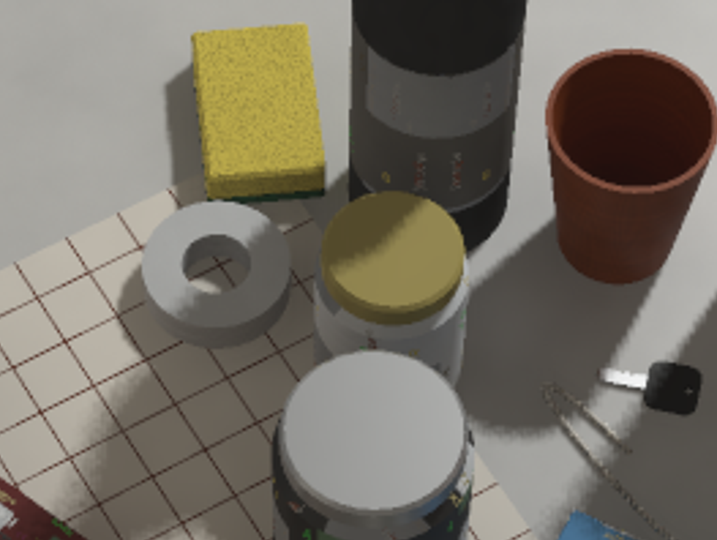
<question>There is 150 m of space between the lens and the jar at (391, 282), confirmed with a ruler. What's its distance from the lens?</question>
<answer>Roughly 1.44 m. The 150 m figure must have the wrong number or unit.</answer>
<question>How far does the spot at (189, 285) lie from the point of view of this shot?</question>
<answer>1.53 m</answer>
